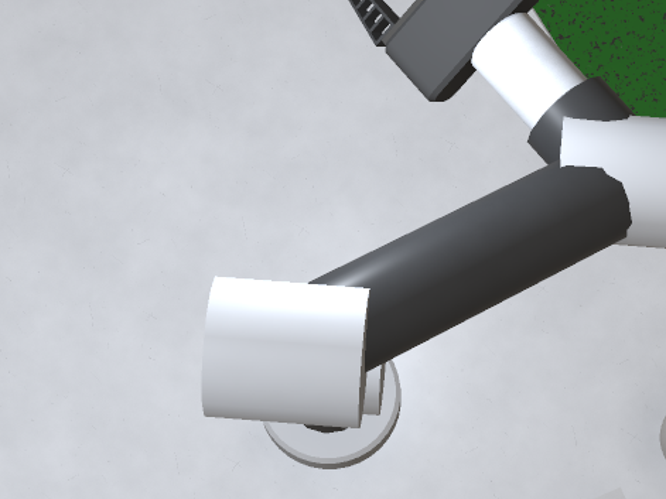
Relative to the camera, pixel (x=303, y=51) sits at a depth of 210 cm.
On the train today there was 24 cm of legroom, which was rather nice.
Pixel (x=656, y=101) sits 300 cm from the camera.
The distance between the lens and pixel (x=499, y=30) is 167 cm.
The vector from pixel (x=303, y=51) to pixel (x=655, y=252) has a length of 37 cm.
